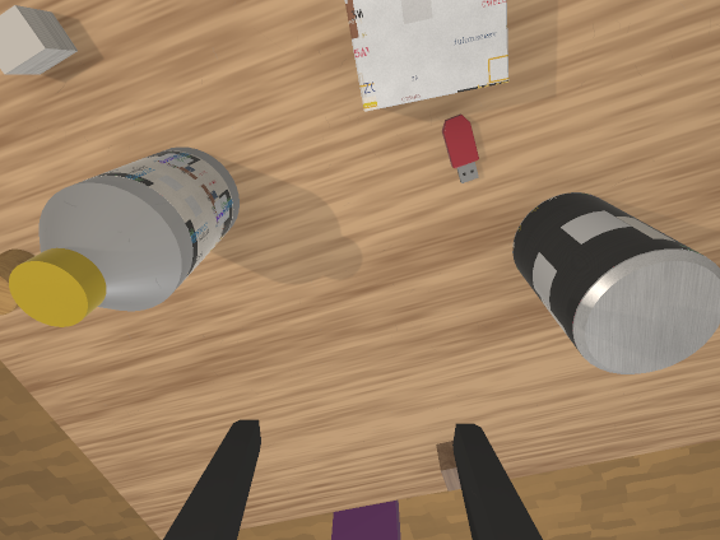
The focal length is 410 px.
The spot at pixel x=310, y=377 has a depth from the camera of 36.2 cm.
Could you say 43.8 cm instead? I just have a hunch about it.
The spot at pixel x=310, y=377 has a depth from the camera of 36.2 cm.
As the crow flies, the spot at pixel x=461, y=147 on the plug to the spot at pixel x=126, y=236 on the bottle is 19.9 cm.
